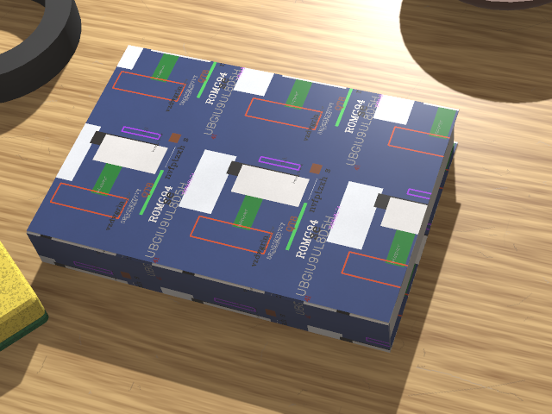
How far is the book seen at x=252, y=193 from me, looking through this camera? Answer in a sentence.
Along the camera's viewing axis, the book seen at x=252, y=193 is 581mm out.

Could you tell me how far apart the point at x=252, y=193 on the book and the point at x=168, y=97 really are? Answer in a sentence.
The distance from the point at x=252, y=193 on the book to the point at x=168, y=97 is 87mm.

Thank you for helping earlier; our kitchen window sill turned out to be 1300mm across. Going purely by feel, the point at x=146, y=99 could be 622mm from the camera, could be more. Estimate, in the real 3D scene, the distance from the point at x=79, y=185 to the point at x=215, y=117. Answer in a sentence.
From the point at x=79, y=185 to the point at x=215, y=117 it is 84mm.

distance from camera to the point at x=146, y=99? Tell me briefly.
The depth at the point at x=146, y=99 is 626mm.

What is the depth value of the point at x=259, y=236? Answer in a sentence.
In camera coordinates, the point at x=259, y=236 has a depth of 565mm.

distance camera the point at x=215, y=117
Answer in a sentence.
Along the camera's viewing axis, the point at x=215, y=117 is 613mm out.

